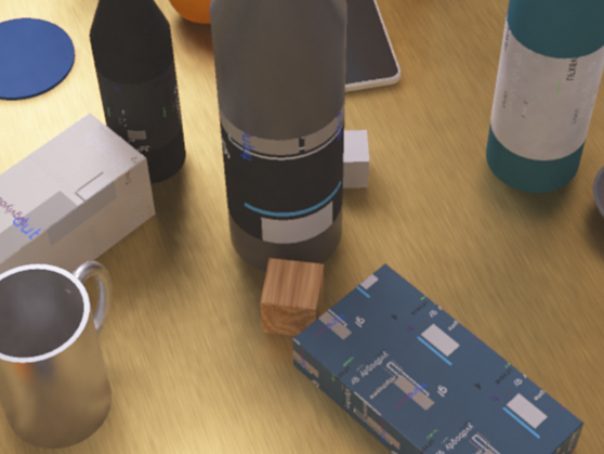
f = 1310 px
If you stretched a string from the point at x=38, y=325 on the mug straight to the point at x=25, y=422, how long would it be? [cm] 7
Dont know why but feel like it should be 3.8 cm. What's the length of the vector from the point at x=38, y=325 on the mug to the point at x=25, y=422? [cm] 7
